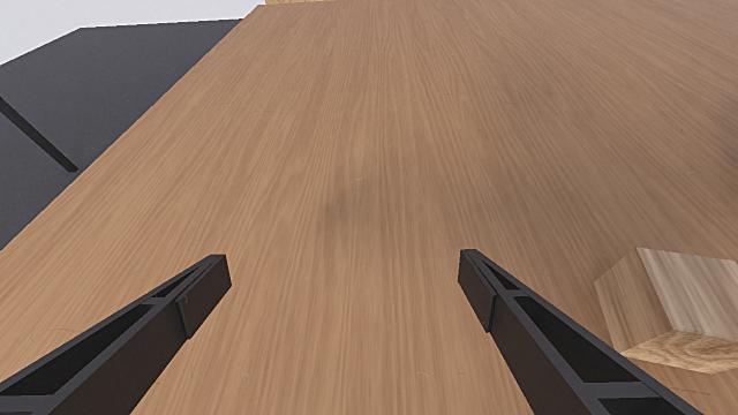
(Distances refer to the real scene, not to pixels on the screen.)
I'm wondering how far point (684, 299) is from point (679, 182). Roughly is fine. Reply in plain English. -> approx 13 cm
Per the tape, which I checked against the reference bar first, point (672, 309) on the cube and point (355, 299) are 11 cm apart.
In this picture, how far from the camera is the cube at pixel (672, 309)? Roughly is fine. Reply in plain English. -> The camera is 9 cm from the cube at pixel (672, 309).
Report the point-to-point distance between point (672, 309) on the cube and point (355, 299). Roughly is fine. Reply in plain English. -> Straight line: 11 cm.
